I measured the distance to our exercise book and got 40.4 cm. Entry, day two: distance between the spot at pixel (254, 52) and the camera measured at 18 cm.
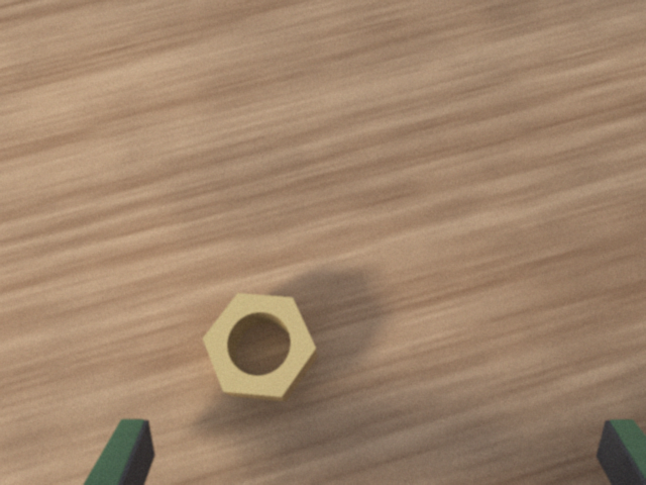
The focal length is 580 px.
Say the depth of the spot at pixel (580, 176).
16.2 cm
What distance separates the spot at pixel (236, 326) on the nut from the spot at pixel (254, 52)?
8.9 cm
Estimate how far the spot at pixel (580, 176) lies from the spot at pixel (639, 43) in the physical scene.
5.1 cm
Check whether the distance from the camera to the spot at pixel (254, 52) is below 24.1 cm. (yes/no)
yes
